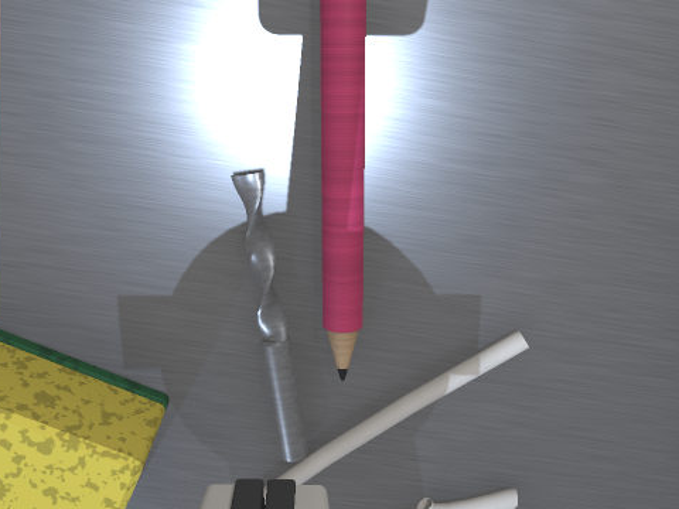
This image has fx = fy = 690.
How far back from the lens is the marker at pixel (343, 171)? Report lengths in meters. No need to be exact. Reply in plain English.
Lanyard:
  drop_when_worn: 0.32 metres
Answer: In camera coordinates, the marker at pixel (343, 171) has a depth of 0.2 metres.
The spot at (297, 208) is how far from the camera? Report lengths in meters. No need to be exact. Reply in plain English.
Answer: Along the camera's viewing axis, the spot at (297, 208) is 0.21 metres out.
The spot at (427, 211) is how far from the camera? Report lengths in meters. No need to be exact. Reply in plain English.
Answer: The distance from the camera to the spot at (427, 211) is 0.21 metres.
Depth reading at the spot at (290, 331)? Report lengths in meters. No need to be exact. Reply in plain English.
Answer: The camera sees the spot at (290, 331) at a depth of 0.23 metres.
